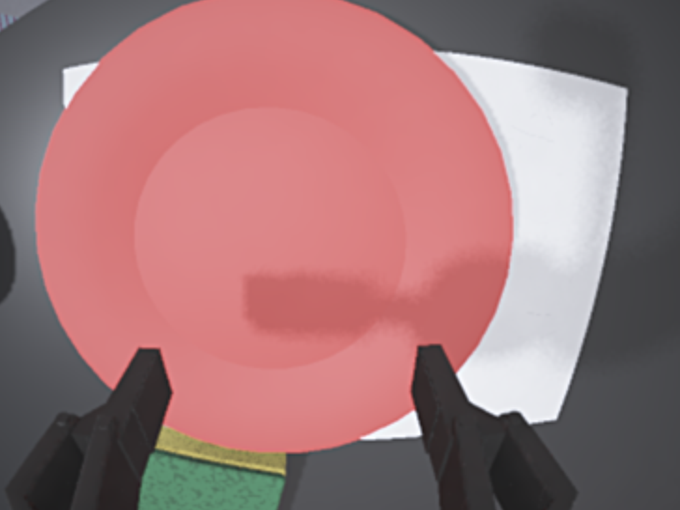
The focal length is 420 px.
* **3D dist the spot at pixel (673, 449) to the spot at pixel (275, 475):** 372 mm
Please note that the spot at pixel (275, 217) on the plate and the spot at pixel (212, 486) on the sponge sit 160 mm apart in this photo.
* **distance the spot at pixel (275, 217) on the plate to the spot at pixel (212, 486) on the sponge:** 160 mm
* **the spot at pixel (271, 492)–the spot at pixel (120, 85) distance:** 226 mm
